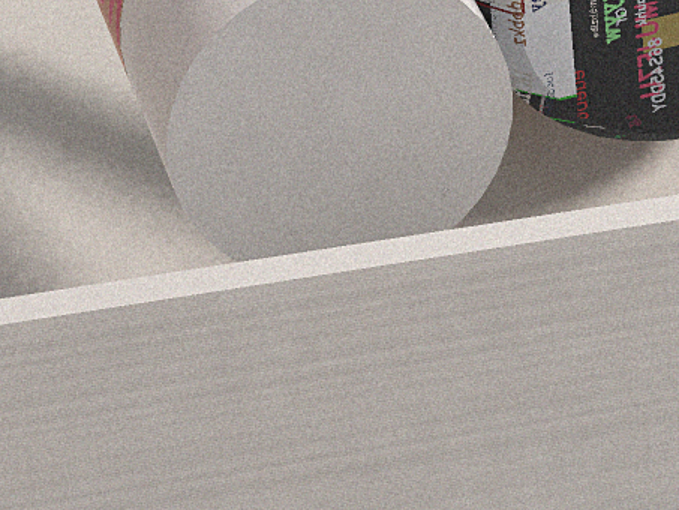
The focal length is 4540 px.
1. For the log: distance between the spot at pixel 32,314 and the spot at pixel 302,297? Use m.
0.044
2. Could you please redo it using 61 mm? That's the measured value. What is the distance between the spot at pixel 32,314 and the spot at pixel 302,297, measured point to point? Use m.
0.061
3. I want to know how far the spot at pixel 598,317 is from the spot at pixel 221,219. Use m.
0.092
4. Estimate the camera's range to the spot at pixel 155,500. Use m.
1.047
